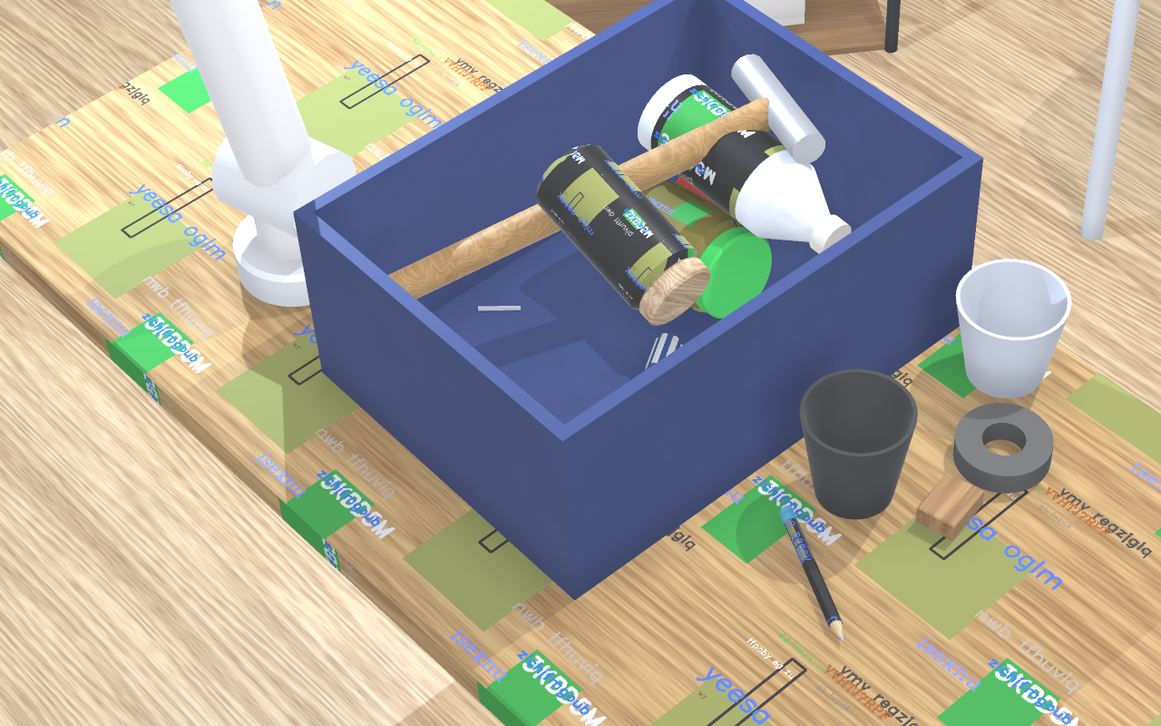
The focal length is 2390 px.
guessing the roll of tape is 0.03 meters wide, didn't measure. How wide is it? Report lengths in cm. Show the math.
Depth ~ 173.7 cm
Endpoints: (954, 442), (1051, 453)
Apparent size = sqrt((1051 - 954)**2 + (453 - 442)**2) = 98 px
Actual size = depth * apparent size / focal length = 173.7 * 98 / 2390 = 7.1 cm
